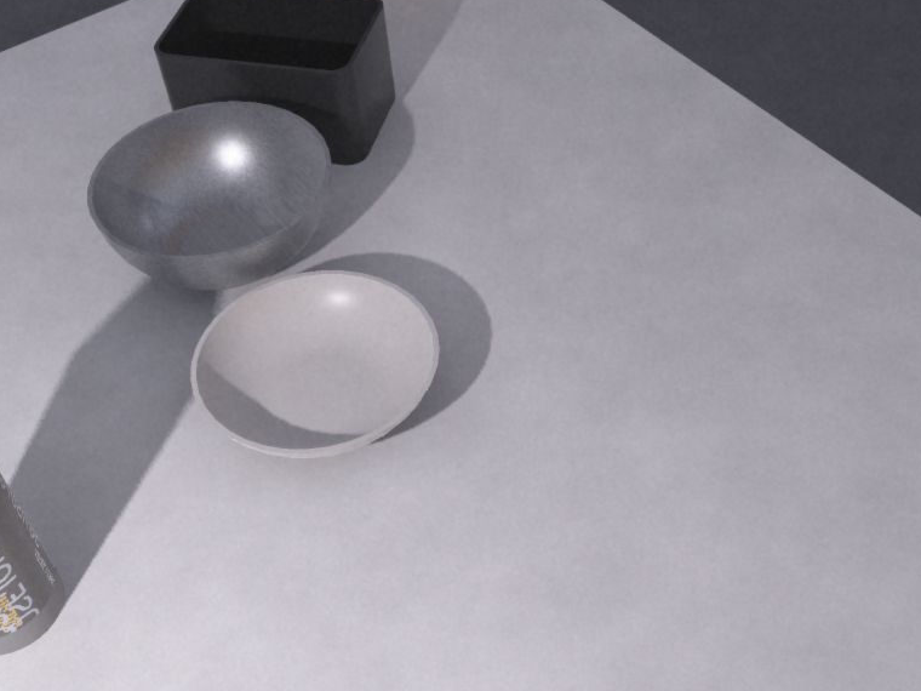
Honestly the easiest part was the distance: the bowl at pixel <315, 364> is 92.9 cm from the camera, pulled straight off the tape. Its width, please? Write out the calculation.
Distance = 92.9 cm (your figure)
Edge pixels: (194, 394), (437, 334)
Size in the image = sqrt((437 - 194)**2 + (394 - 334)**2) = 250 px
Focal length ~ 1270 px
Real size = distance * size in the image / focal length = 92.9 * 250 / 1270 = 18.3 cm
